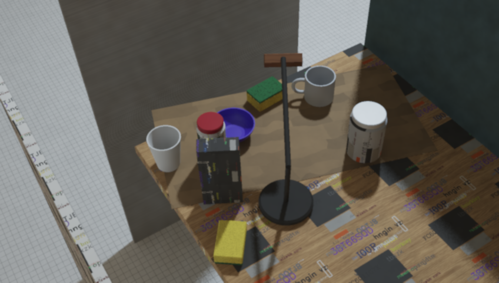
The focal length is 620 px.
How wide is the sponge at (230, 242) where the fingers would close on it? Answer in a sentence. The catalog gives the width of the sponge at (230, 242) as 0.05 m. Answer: The sponge at (230, 242) measures 0.05 m across.
